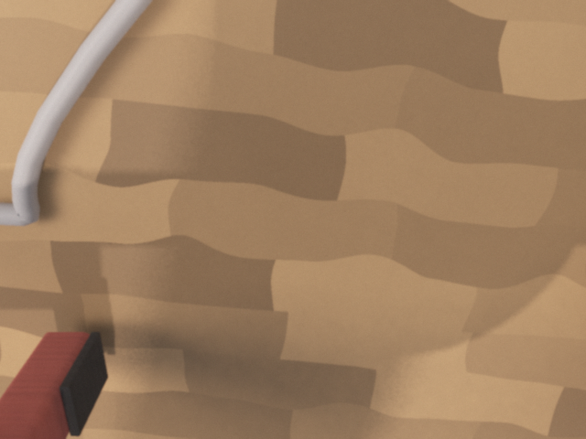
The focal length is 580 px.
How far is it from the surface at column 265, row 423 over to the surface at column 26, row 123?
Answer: 0.074 metres
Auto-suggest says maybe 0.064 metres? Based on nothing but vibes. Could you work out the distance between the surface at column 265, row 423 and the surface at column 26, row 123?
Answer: 0.074 metres
